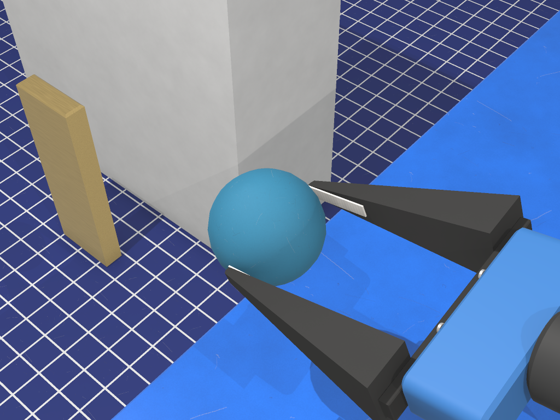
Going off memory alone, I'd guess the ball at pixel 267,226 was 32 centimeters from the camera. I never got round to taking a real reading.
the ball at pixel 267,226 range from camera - 40.6 centimeters
